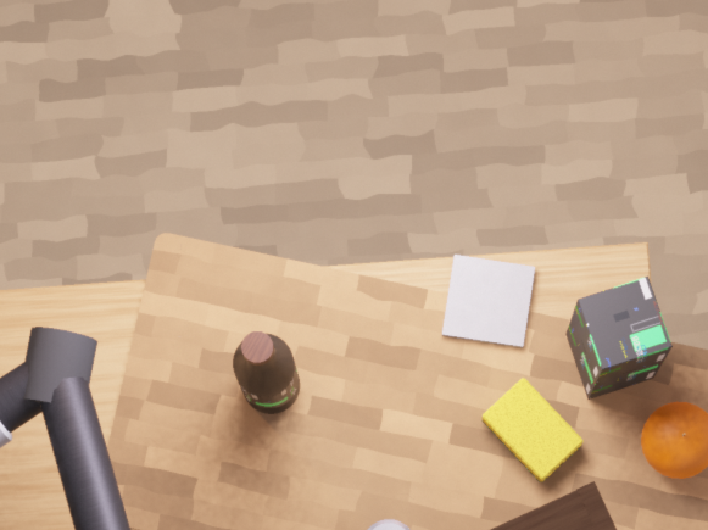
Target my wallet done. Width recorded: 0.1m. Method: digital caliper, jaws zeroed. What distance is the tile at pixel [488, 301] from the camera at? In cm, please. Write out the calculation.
Real size ≈ 8.3 cm
Opposite edges: (449, 295), (528, 307)
Size in pixels = √((528 − 449)² + (307 − 295)²) = 80 px
Focal length ≈ 2490 px
Distance from the camera = focal length × real size ÷ size in pixels = 2490 × 8.3 ÷ 80 = 258.3 cm
